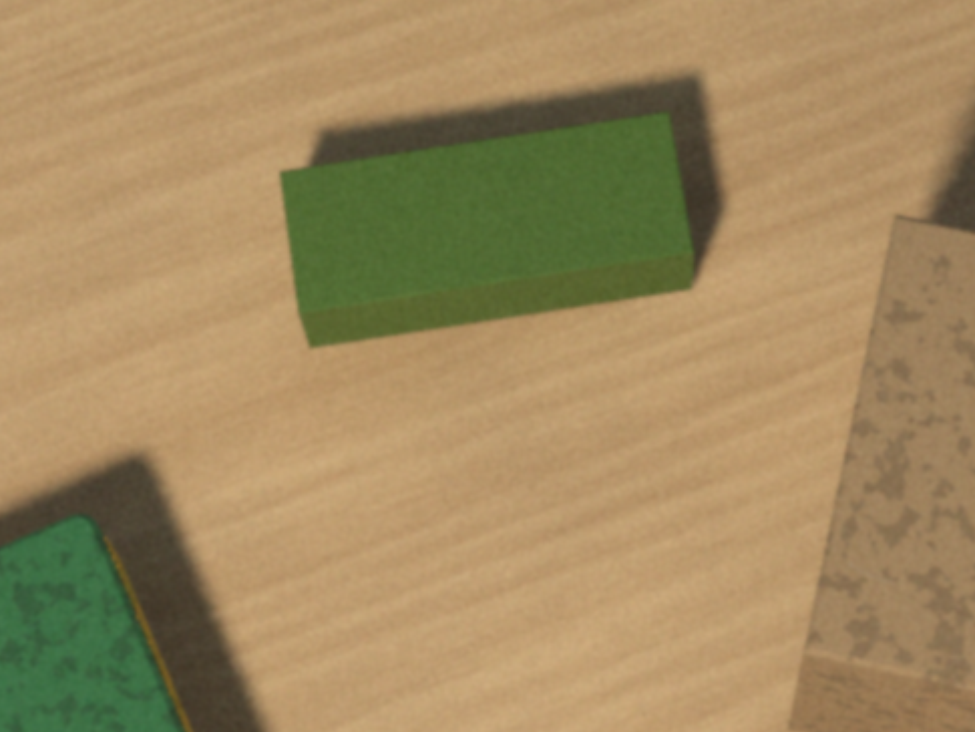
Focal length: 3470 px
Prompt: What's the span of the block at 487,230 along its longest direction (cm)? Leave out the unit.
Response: 6.6

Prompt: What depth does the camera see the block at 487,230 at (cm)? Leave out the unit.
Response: 57.8

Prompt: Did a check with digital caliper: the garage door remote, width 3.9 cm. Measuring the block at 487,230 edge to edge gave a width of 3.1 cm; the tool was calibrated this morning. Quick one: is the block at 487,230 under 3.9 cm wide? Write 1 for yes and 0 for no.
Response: 1

